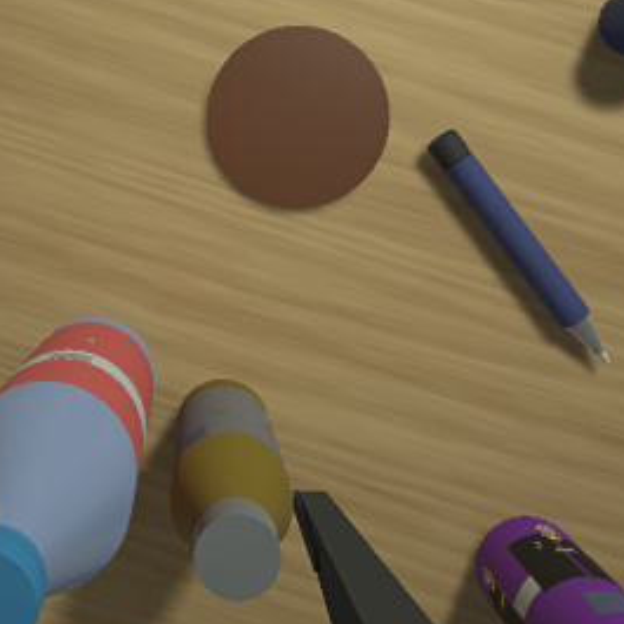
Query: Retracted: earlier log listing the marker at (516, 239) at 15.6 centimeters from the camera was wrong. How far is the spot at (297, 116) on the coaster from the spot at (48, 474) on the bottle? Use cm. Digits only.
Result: 22.9
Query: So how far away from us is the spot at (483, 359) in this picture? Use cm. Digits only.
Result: 42.1
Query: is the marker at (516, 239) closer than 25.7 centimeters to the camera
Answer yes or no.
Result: No.
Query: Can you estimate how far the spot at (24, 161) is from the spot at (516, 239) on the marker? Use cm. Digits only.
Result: 25.7
